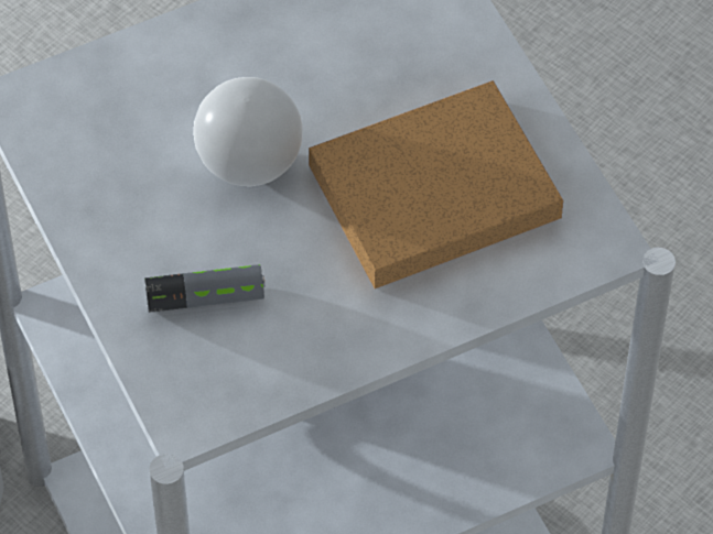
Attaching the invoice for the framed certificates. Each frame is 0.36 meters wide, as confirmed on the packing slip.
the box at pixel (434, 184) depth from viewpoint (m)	1.83
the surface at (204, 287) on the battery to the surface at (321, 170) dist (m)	0.11
